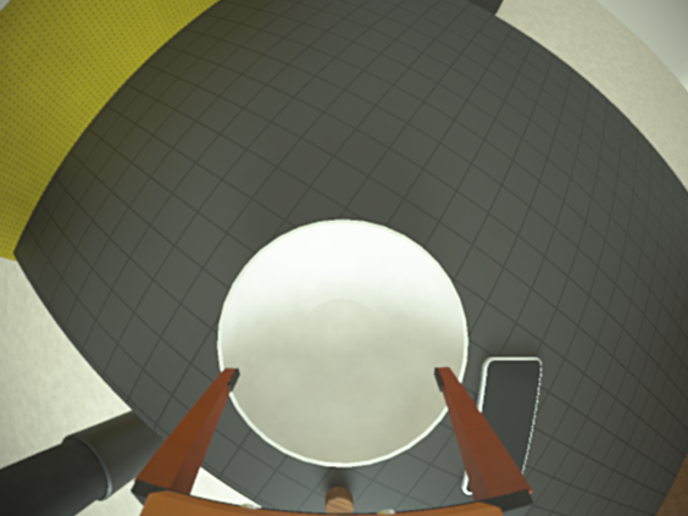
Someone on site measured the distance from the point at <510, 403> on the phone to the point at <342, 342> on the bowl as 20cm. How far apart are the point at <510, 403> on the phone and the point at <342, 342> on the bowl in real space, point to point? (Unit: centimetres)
The stated value is 20 centimeters.
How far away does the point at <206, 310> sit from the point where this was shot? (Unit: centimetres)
The depth is 30.2 centimeters.
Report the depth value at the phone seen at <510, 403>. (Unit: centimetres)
28.4 centimeters.
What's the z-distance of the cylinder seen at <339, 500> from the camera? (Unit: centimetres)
24.6 centimeters.
